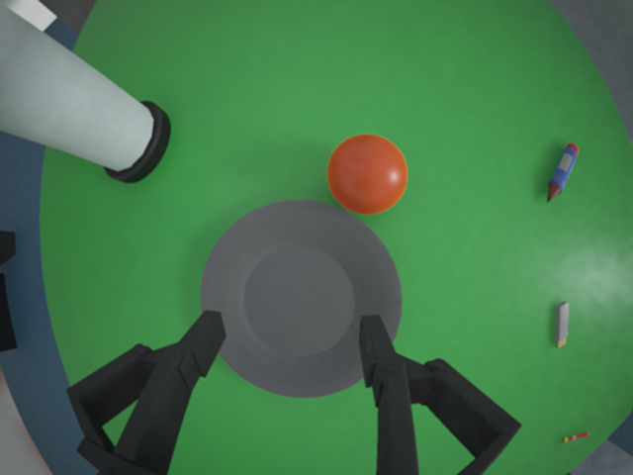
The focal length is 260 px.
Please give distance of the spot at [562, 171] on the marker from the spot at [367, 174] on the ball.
8.9 inches
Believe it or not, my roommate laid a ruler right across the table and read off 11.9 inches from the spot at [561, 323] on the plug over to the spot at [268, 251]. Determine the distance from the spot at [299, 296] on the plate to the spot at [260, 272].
1.4 inches
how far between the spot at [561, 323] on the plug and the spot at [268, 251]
11.9 inches
